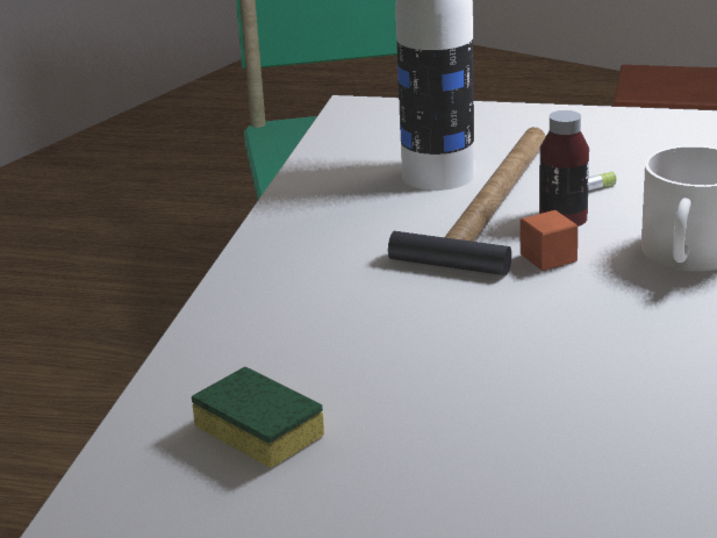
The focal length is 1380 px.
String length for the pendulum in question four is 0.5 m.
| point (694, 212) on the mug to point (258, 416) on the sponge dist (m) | 0.443 |
